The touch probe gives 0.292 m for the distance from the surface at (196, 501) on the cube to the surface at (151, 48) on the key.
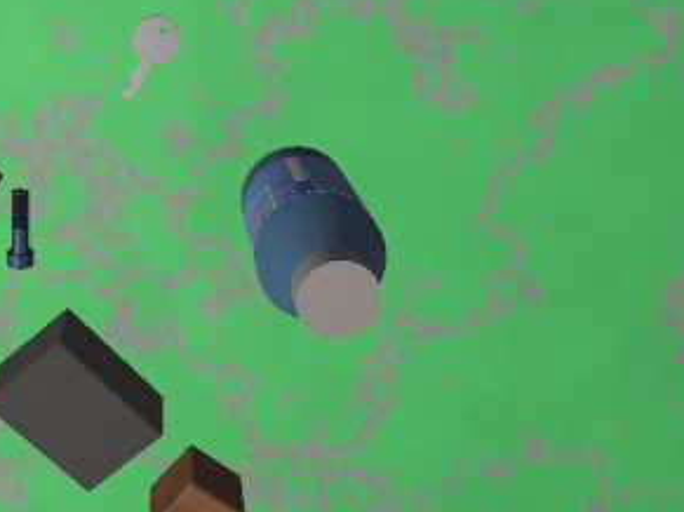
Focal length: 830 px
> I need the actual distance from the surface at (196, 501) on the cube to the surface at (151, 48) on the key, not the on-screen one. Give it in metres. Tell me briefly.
I get 0.292 m.
